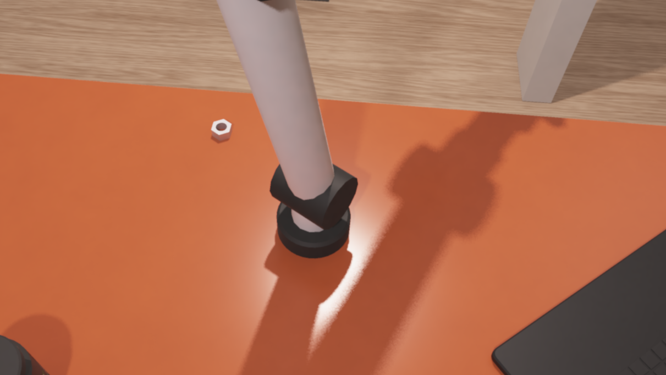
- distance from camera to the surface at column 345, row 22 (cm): 218.5
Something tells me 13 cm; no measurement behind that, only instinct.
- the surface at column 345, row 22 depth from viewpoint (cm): 218.5
